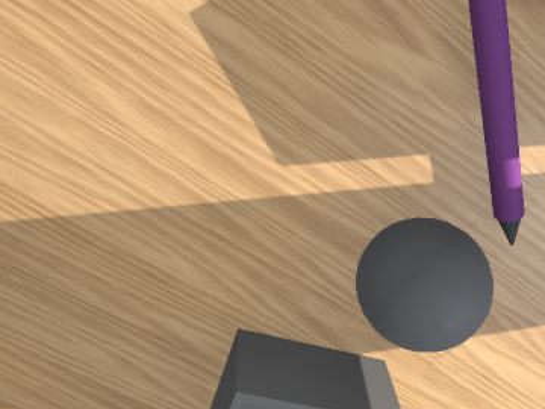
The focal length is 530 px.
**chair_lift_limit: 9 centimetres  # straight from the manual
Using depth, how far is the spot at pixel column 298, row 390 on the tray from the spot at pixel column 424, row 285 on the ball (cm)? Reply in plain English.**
I'd say 7.3 cm.

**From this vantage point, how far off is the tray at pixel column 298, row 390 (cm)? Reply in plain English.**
The camera is 21.5 cm from the tray at pixel column 298, row 390.

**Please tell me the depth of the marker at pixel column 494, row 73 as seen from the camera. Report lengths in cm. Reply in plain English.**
It's roughly 18.2 cm from the lens.

